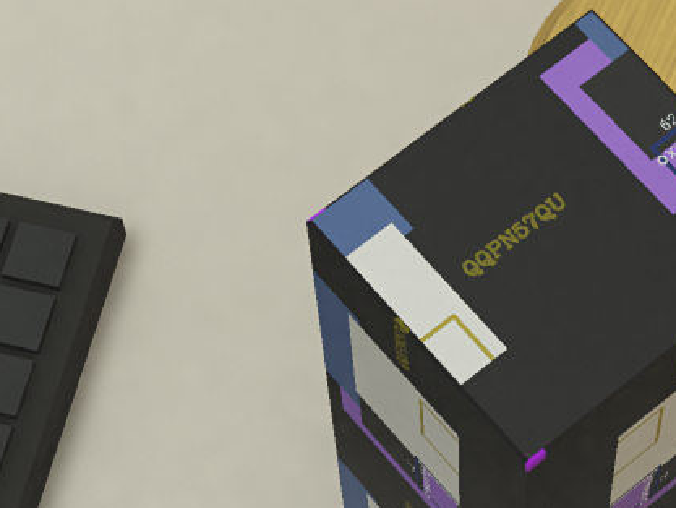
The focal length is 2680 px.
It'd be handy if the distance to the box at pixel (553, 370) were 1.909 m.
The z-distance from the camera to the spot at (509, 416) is 0.489 m.
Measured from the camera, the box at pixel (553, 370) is 0.493 m away.
